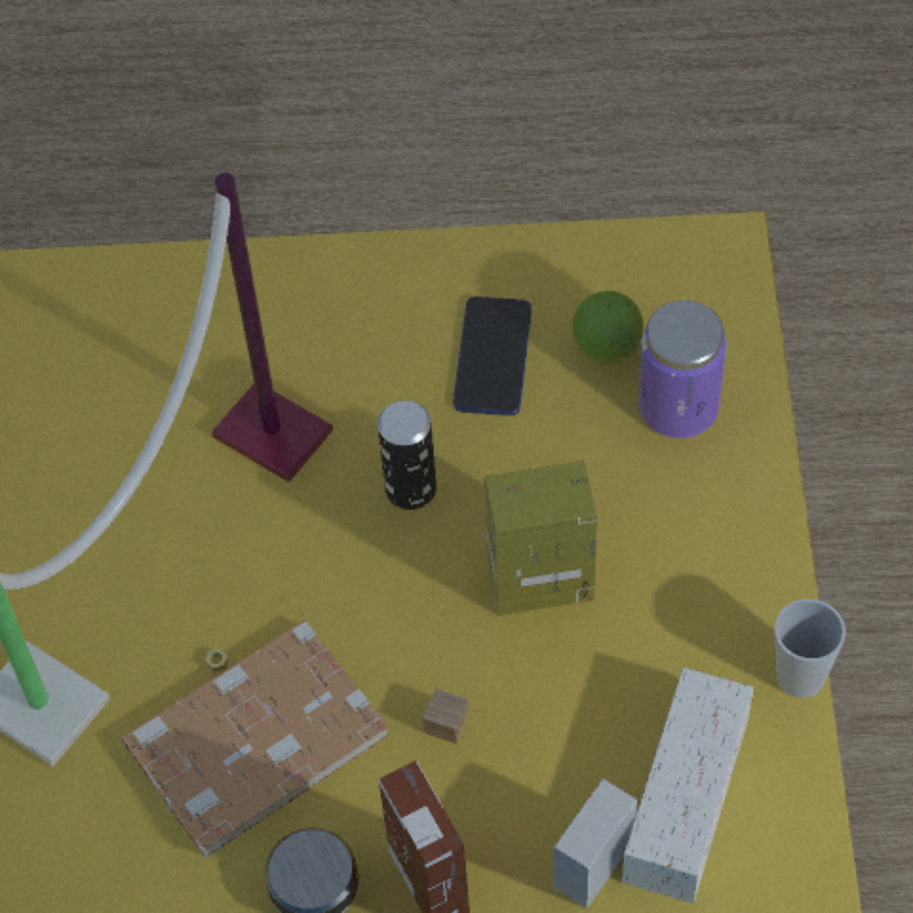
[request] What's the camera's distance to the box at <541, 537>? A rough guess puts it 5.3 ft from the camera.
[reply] 7.2 ft
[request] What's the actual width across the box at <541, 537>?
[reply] 0.3 ft
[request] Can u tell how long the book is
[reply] 0.7 ft
